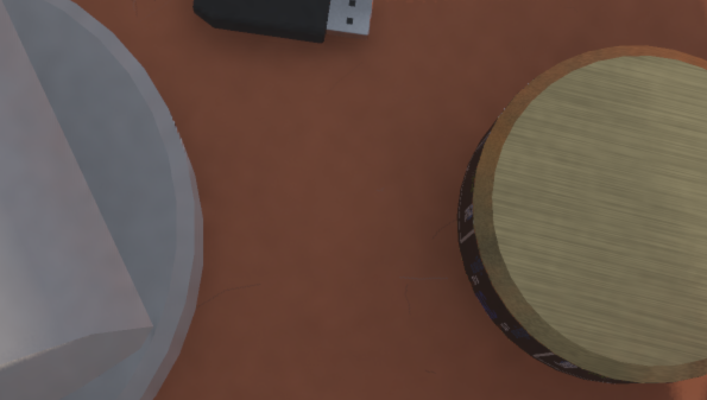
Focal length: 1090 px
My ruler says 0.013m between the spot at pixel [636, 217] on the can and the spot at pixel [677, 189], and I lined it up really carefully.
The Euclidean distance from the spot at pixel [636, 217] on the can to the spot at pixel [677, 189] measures 0.013m.
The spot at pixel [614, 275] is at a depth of 0.271m.
